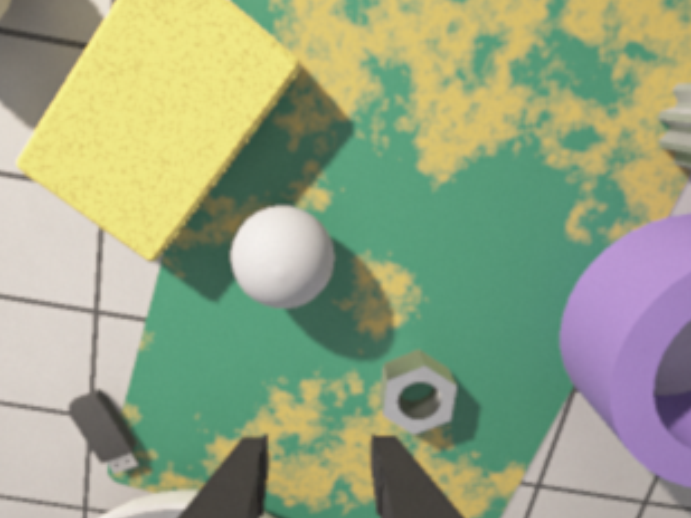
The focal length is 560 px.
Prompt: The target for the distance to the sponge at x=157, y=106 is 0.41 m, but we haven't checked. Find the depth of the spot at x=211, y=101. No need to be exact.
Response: ~0.21 m.

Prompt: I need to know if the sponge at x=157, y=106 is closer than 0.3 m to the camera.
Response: Yes.

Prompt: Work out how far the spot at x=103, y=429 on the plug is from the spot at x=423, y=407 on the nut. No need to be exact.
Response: ~0.16 m.

